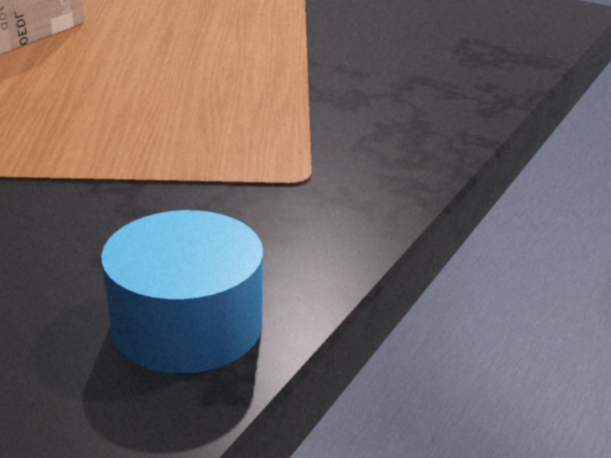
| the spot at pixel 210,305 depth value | 213 millimeters |
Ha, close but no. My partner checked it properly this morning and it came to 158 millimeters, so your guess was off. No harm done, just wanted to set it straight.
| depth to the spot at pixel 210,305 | 158 millimeters |
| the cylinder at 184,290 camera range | 158 millimeters |
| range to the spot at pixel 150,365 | 165 millimeters |
